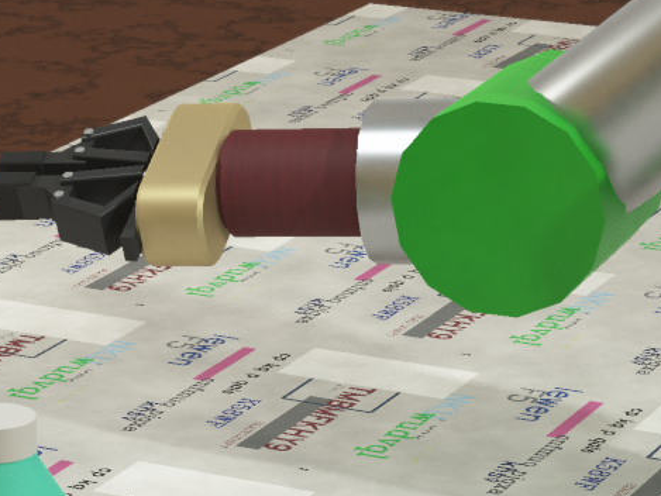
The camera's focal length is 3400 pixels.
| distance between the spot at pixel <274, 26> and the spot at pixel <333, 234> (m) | 4.27 |
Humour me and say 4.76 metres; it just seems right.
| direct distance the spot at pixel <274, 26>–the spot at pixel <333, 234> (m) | 4.27 |
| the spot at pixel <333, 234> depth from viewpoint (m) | 1.5 |
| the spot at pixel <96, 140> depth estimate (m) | 1.55 |
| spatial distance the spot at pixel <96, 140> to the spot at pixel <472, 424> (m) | 0.22 |
